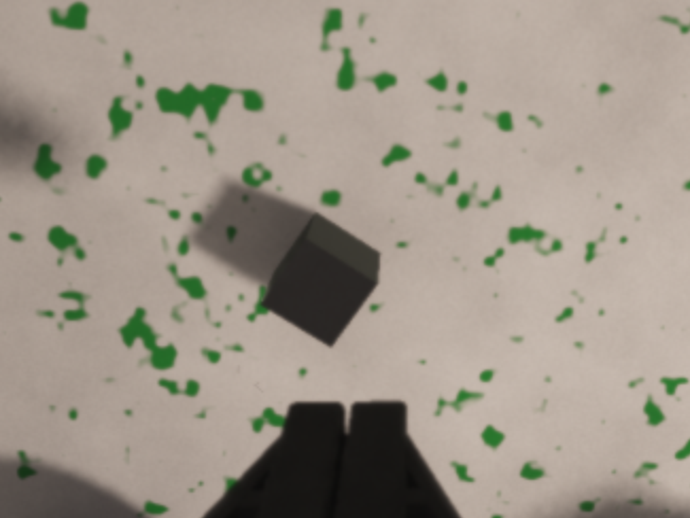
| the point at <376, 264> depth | 0.169 meters. |
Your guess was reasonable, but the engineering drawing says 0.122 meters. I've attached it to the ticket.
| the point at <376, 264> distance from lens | 0.122 meters. |
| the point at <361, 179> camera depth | 0.123 meters. |
